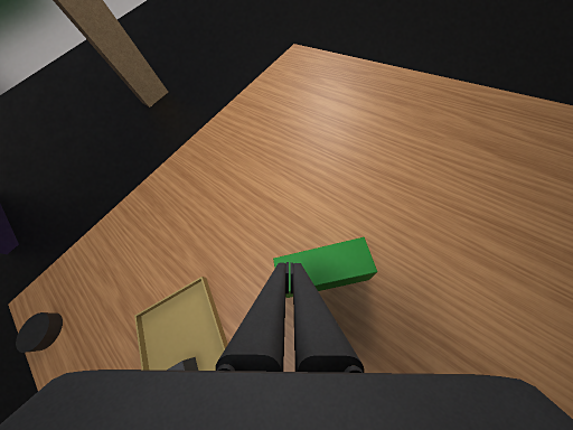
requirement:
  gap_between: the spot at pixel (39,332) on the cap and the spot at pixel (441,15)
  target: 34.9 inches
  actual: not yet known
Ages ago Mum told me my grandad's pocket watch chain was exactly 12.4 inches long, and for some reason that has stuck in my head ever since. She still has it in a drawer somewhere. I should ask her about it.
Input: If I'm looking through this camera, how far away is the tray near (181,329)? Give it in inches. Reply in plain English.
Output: Seen from the camera, the tray near (181,329) lies at a depth of 10.3 inches.
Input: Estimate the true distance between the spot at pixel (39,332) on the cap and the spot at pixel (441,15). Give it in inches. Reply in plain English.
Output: A string stretched from the spot at pixel (39,332) on the cap to the spot at pixel (441,15) would measure 109.8 inches.
